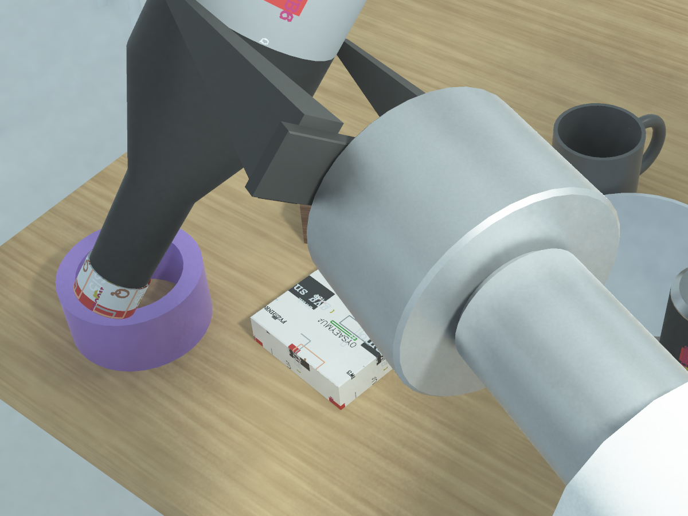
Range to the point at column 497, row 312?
Roughly 0.313 meters
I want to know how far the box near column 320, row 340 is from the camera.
Roughly 0.76 meters
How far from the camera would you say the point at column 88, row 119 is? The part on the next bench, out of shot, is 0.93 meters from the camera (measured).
Roughly 2.512 meters
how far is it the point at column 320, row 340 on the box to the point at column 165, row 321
Roughly 0.106 meters
